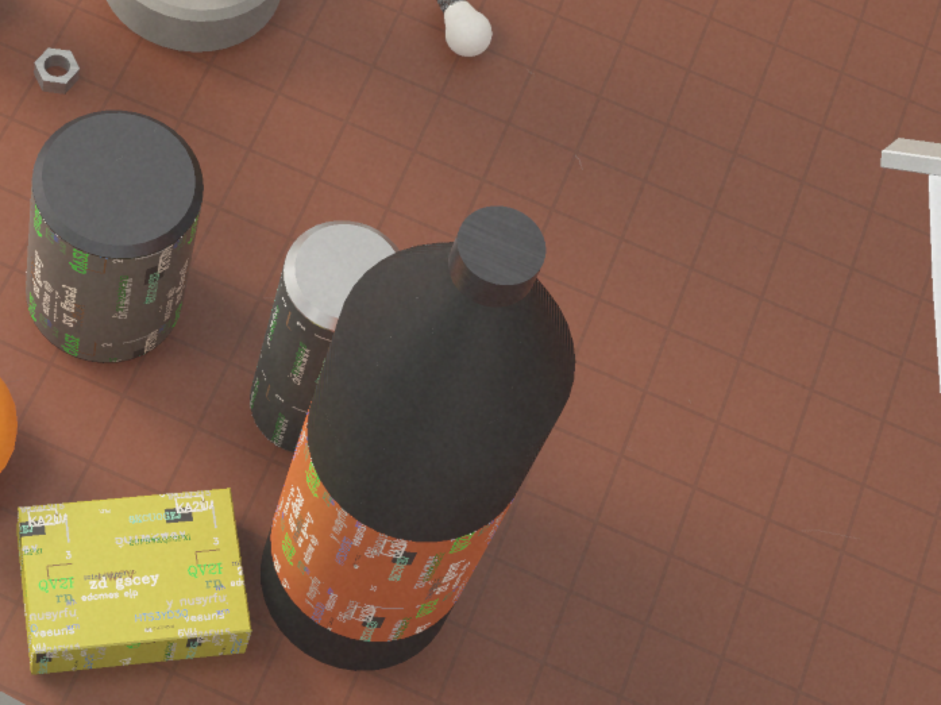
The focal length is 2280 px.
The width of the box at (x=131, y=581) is 9.4 centimeters.
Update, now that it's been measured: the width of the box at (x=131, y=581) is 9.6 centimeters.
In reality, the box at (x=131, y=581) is 9.6 centimeters wide.
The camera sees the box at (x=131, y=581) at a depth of 100 centimeters.
